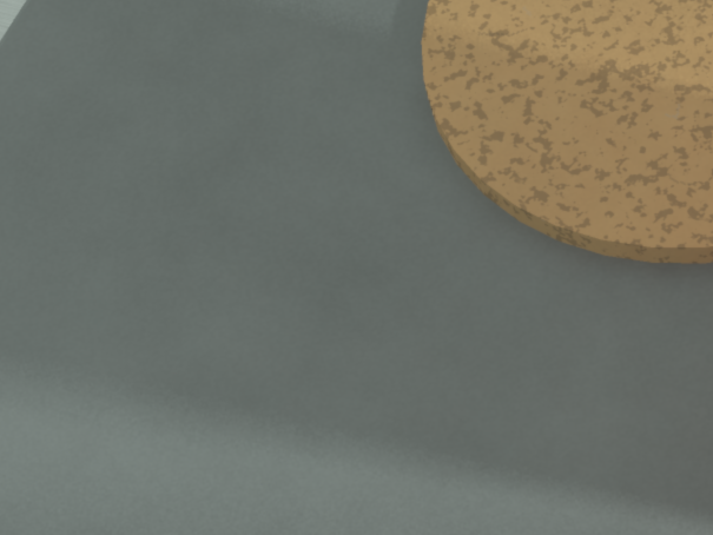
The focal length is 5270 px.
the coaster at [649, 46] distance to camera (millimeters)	855
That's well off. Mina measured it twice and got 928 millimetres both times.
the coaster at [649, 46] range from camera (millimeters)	928
